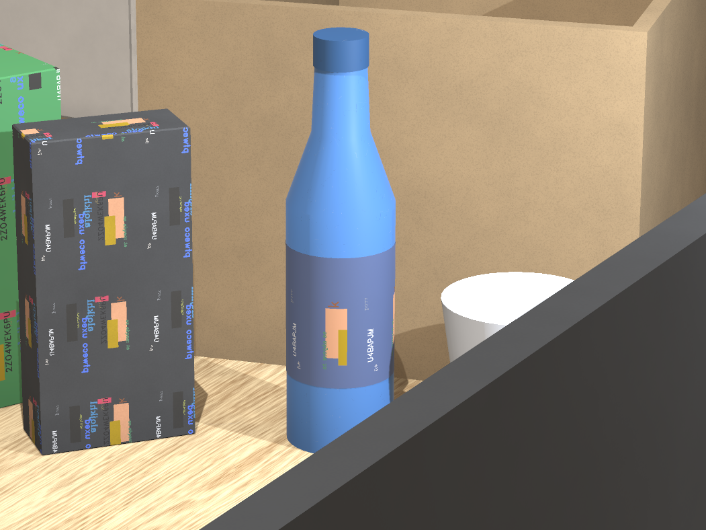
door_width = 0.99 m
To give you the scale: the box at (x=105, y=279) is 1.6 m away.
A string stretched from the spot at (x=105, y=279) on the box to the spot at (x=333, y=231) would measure 0.14 m.
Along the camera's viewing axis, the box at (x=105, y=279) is 1.6 m out.
